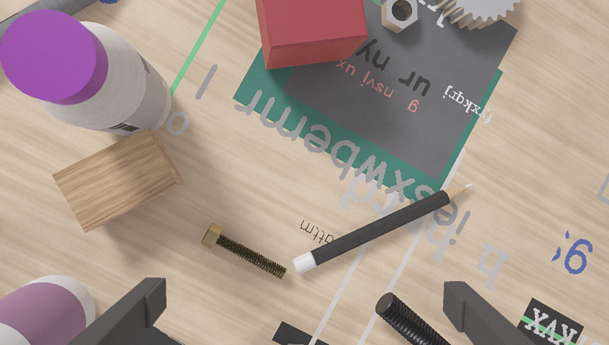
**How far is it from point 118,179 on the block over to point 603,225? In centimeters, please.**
31.1

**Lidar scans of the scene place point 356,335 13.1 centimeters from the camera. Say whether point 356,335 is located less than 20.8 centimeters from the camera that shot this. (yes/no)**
yes

